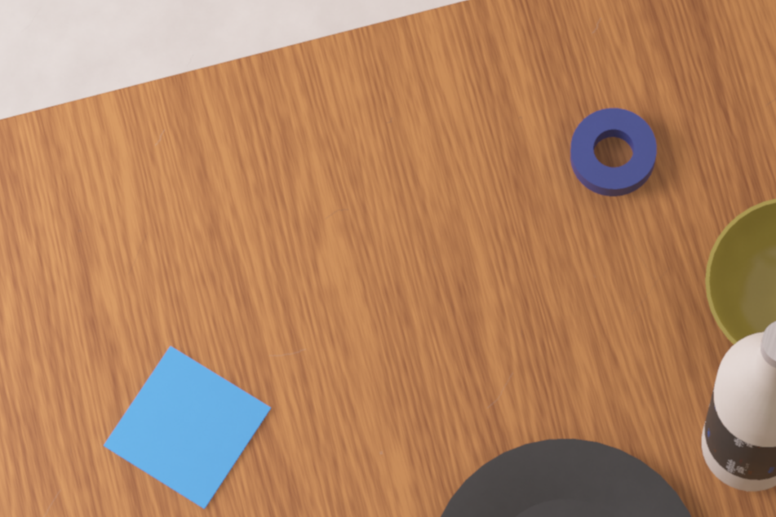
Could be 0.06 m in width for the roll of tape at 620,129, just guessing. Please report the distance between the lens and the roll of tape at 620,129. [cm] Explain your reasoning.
Physical size ≈ 6.7 cm
Edge pixels: (570, 152), (656, 152)
Size in the image = 656 − 570 = 86 px
Focal length ≈ 2960 px
Distance from the camera = focal length × physical size / size in the image = 2960 × 6.7 / 86 = 230.6 cm
